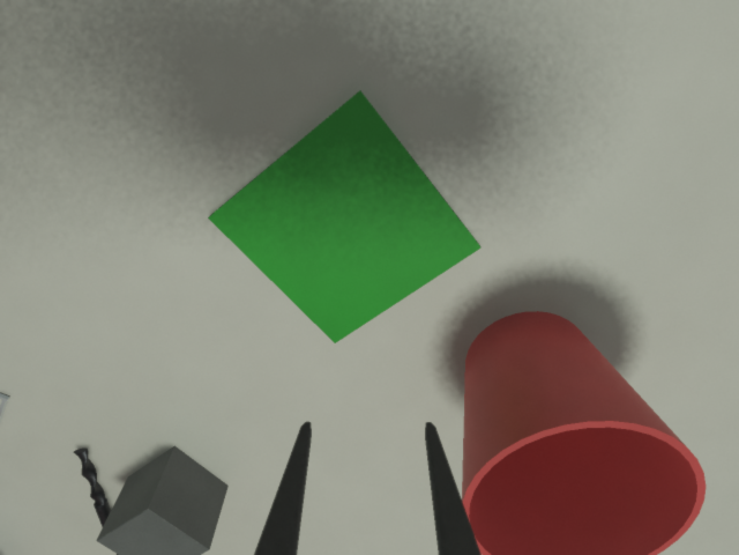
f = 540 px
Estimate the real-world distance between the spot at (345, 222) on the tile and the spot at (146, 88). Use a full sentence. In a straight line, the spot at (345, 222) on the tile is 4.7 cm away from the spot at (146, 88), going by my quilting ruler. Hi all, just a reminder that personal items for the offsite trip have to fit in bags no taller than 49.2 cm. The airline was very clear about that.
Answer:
Measured in 3D, the distance from the spot at (345, 222) on the tile to the spot at (146, 88) is 4.7 cm.
